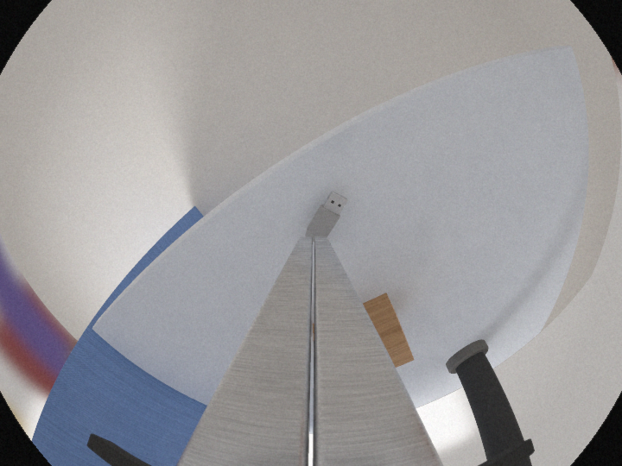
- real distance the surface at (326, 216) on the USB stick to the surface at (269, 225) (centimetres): 4.3
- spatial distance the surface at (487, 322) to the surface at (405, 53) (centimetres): 89.9
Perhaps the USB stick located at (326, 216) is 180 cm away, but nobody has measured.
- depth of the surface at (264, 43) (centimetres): 55.6
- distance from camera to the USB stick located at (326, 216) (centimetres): 14.1
